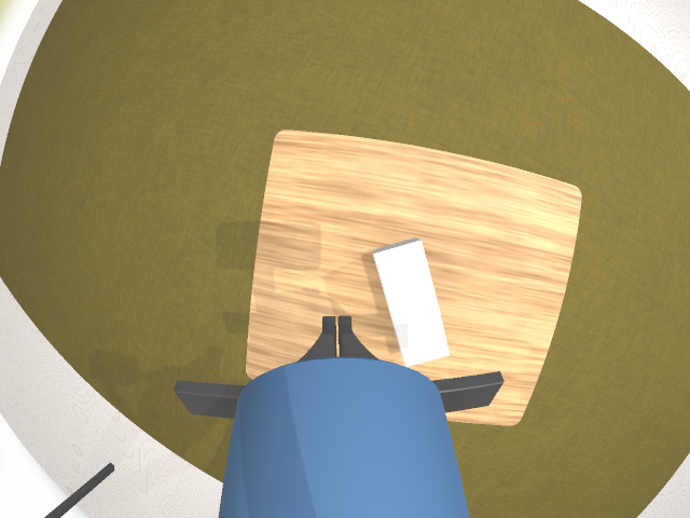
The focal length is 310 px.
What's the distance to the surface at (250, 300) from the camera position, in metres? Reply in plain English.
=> The z-distance from the camera to the surface at (250, 300) is 0.313 m.
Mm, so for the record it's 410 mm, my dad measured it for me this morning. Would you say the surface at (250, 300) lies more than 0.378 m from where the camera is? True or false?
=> True
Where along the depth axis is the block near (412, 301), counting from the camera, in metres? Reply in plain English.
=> The camera sees the block near (412, 301) at a depth of 0.309 m.
